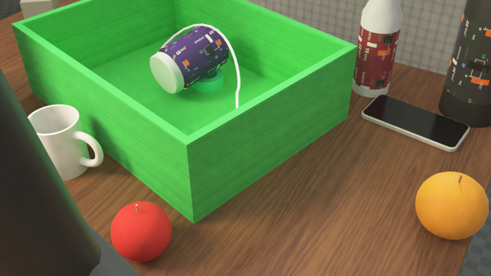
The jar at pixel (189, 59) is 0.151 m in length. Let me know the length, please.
The span of the jar at pixel (189, 59) along its longest direction is 0.151 m.
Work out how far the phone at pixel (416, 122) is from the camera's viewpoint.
Seen from the camera, the phone at pixel (416, 122) lies at a depth of 0.952 m.
